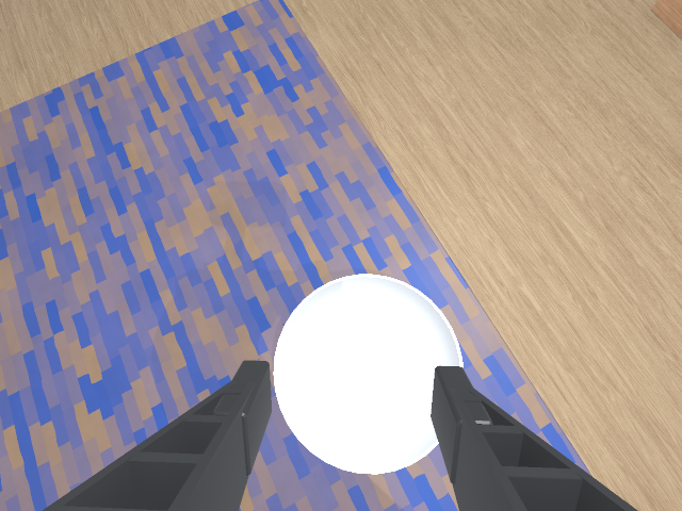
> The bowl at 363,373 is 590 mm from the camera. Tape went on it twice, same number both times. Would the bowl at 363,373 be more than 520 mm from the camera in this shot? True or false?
True
